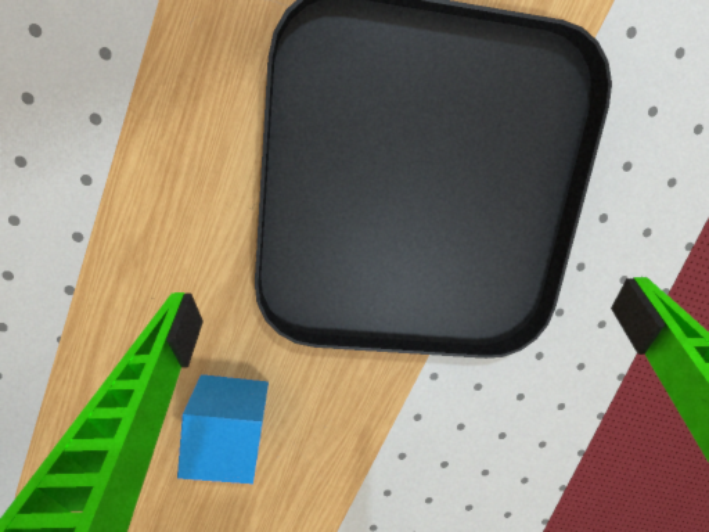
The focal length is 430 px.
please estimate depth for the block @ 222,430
301 mm
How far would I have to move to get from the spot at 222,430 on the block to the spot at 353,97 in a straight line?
245 mm
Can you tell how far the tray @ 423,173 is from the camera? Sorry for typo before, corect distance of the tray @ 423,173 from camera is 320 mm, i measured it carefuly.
320 mm
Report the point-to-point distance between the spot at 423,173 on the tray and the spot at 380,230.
52 mm
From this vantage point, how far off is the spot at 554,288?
341 mm
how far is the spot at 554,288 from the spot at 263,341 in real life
234 mm
